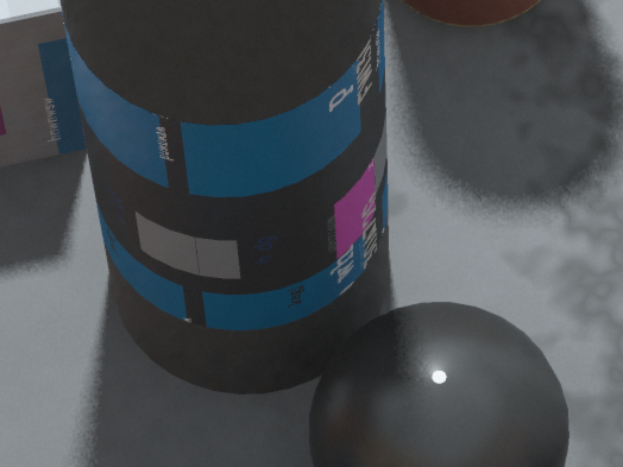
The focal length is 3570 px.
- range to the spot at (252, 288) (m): 0.9
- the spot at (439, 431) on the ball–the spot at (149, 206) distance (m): 0.09
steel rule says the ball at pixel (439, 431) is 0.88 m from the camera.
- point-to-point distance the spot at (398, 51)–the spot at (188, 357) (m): 0.12
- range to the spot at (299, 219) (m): 0.87
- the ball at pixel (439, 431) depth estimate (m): 0.88
